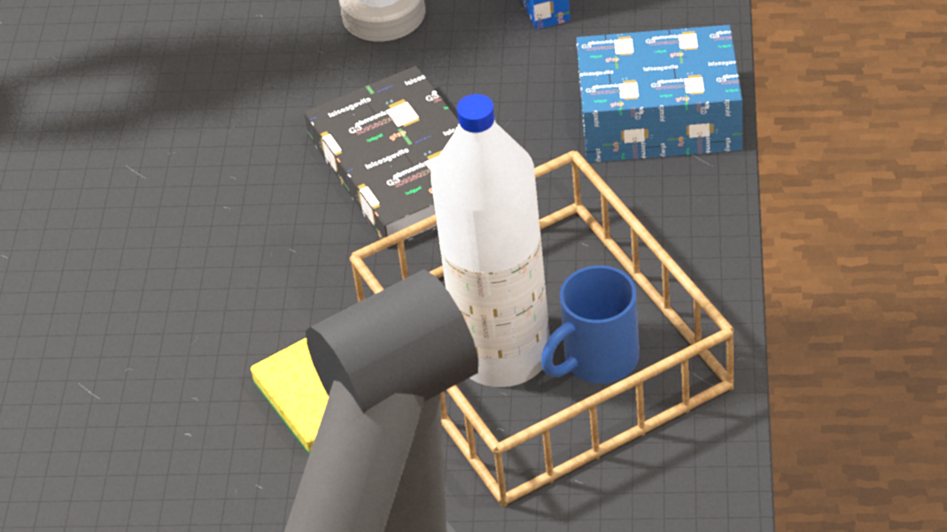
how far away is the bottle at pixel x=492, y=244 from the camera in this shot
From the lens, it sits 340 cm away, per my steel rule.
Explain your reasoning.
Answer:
Depth = 340.0 cm (given)
No estimate is needed, so the answer is 340.0 cm.
